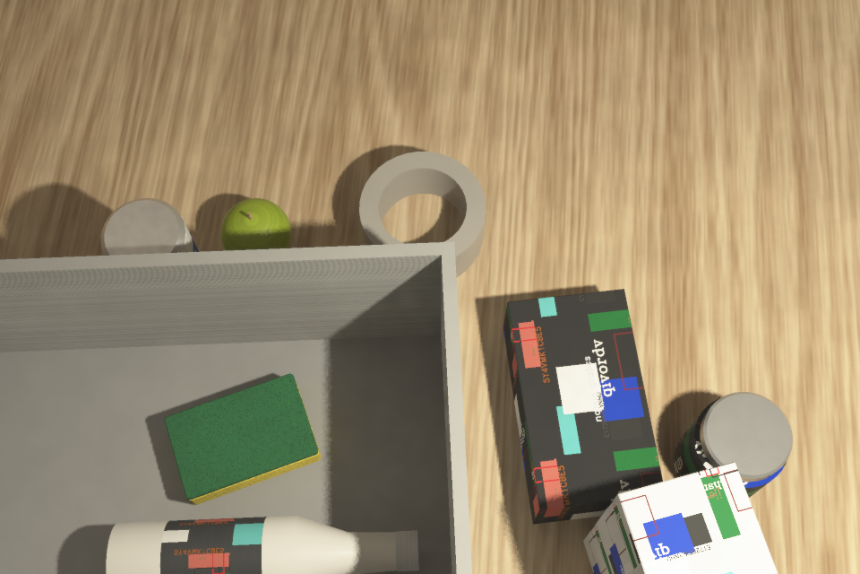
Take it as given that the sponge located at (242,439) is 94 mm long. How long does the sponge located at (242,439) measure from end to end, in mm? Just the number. 94
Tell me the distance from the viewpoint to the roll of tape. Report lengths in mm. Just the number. 817
